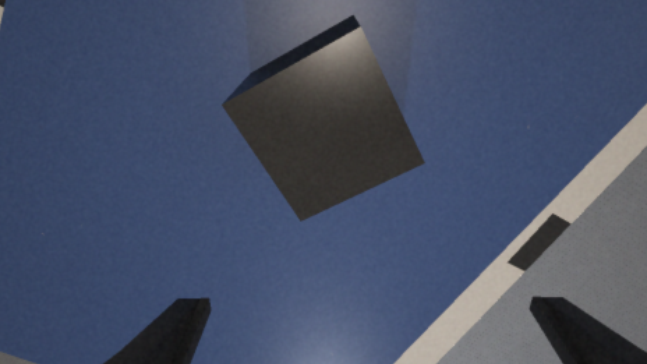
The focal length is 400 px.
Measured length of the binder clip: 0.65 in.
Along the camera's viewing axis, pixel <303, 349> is 12 in out.
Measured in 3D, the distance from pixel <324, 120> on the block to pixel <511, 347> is 56 in.
